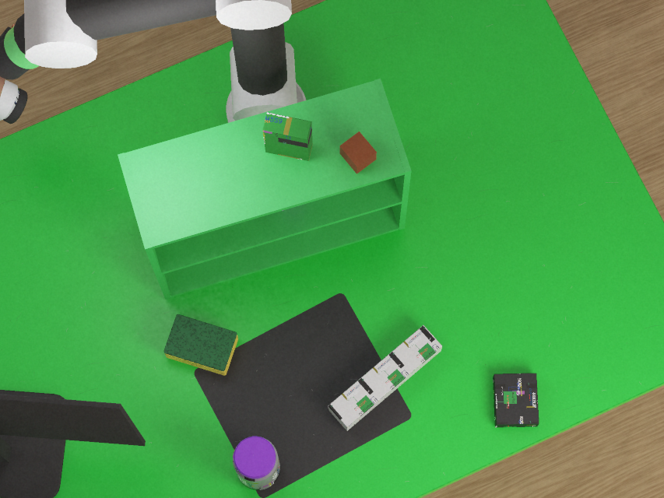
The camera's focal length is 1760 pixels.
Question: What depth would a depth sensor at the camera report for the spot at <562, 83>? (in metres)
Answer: Roughly 2.95 m.

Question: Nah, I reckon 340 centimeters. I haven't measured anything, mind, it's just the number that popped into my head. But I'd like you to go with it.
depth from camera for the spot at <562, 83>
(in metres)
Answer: Its depth is about 2.95 m.

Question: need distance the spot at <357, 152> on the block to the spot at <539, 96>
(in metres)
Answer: I get 0.51 m.

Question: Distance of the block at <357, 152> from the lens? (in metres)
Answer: Estimated at 2.56 m.

